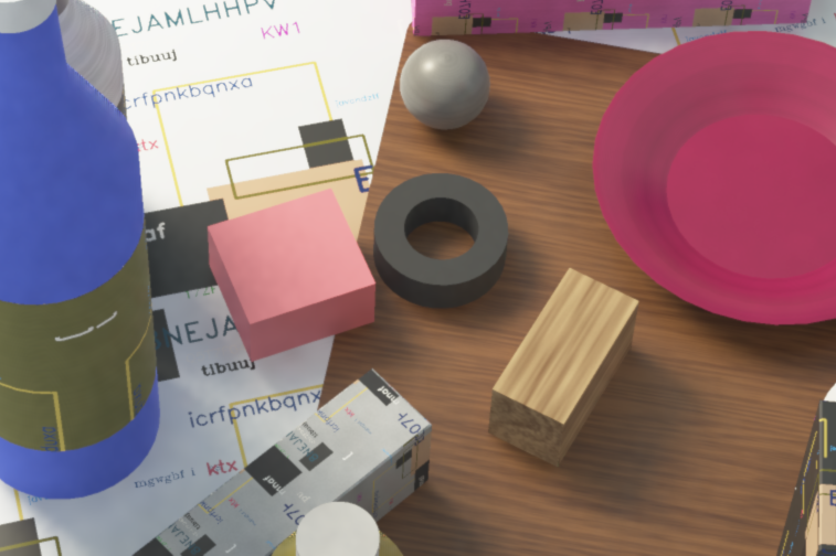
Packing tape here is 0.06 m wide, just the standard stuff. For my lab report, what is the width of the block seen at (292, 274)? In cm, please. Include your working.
Distance from the camera ≈ 124.5 cm
Edge pixels: (223, 296), (359, 251)
Apparent size = √((359 - 223)² + (296 - 251)²) = 143 px
Focal length ≈ 2970 px
True size = distance from the camera × apparent size / focal length = 124.5 × 143 / 2970 = 6.0 cm
